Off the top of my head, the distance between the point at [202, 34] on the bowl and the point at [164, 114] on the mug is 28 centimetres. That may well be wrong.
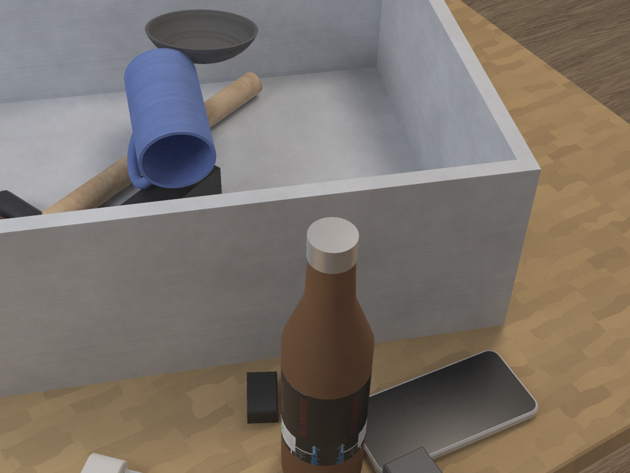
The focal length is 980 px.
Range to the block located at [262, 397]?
About 74.2 centimetres.
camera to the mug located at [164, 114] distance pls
About 80.2 centimetres.
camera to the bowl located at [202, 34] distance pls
About 94.2 centimetres.
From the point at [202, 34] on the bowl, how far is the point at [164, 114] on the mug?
About 17 centimetres.
